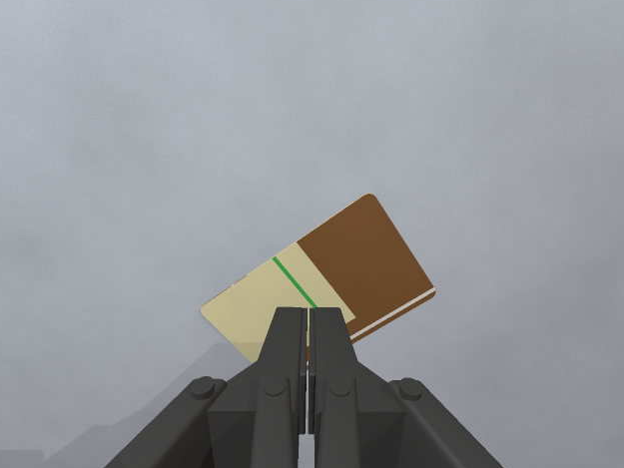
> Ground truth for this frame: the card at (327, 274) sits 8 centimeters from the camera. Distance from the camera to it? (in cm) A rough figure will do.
8 centimeters
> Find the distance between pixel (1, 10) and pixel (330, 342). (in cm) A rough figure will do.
10 centimeters
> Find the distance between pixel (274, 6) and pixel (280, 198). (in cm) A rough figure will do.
4 centimeters
